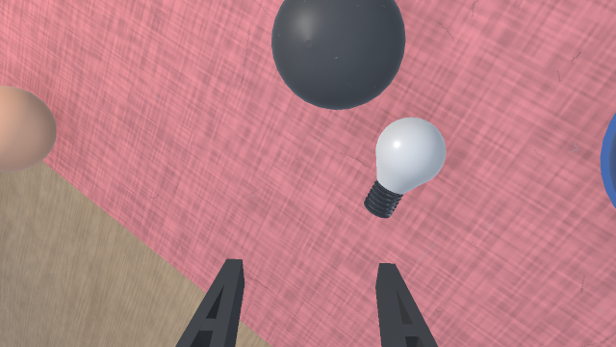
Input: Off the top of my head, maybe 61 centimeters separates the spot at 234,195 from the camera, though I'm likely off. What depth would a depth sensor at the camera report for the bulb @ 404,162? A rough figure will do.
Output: ~22 centimeters
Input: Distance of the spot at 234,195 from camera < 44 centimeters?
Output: Yes
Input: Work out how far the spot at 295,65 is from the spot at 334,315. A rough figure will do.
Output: ~18 centimeters
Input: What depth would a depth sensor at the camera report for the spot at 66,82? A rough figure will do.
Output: ~36 centimeters
